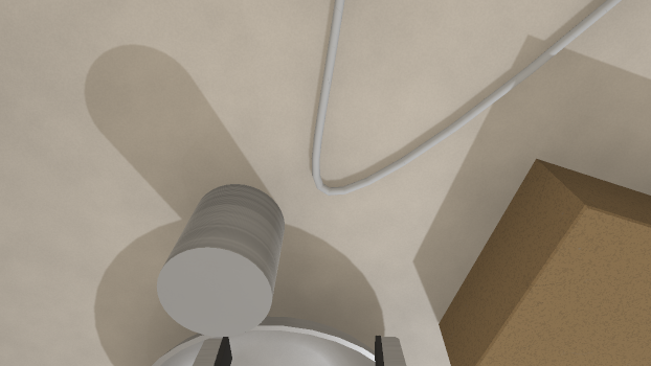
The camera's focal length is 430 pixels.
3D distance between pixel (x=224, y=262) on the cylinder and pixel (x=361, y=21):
0.108 metres.
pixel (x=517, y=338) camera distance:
0.188 metres.
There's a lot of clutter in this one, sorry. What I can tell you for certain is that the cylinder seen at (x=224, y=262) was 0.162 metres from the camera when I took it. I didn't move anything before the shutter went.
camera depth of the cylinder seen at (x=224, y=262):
0.162 metres.
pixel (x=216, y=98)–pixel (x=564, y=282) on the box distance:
0.163 metres.
